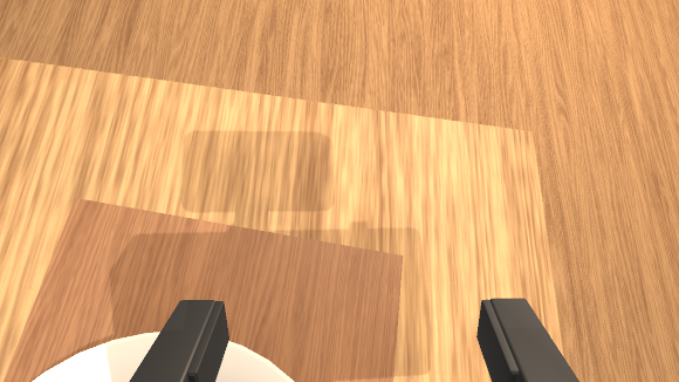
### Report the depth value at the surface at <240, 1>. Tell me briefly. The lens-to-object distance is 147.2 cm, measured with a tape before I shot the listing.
147.2 cm, as you mentioned.

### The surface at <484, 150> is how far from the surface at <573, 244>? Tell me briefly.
102.9 cm

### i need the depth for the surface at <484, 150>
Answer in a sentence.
That's 48.5 cm.

